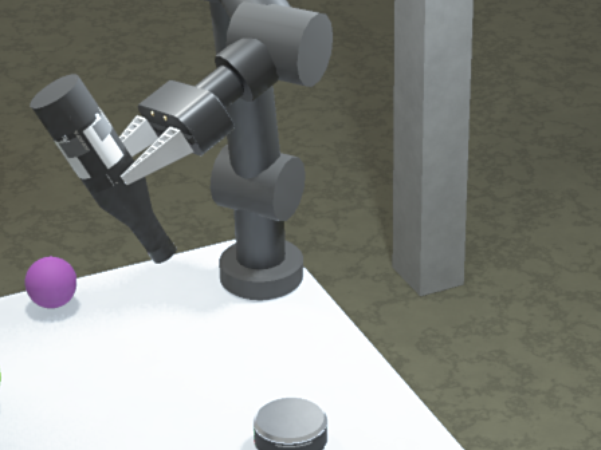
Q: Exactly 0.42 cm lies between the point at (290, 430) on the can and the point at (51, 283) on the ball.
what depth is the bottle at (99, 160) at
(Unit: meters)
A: 1.81 m
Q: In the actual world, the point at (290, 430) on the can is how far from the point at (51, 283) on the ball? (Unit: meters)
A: I think there's been a mix-up: it looks like 0.42 m, not 0.42 cm.
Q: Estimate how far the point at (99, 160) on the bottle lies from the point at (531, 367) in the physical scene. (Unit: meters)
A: 1.63 m
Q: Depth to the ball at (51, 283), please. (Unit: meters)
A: 2.15 m
